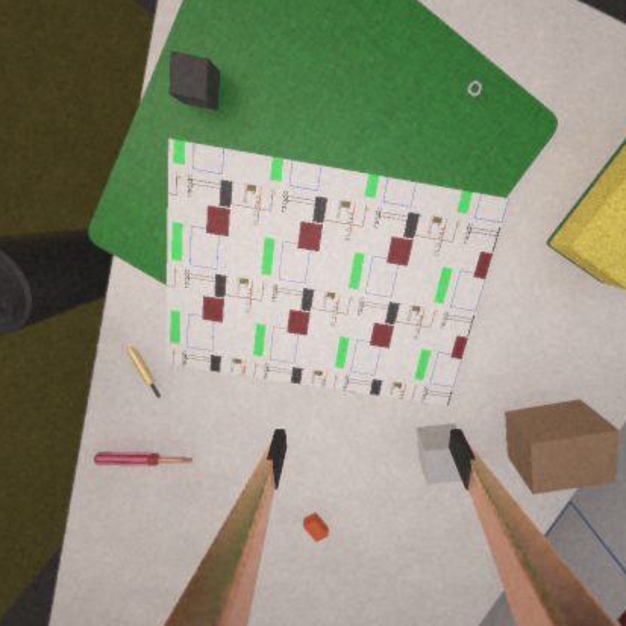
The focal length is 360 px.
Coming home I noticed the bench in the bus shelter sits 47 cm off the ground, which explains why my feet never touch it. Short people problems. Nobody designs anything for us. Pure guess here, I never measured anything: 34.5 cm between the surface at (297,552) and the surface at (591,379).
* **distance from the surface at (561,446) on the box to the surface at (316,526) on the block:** 27.8 cm
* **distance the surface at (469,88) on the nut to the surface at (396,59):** 6.2 cm
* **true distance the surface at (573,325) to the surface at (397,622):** 45.3 cm
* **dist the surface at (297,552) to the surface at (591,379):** 39.6 cm
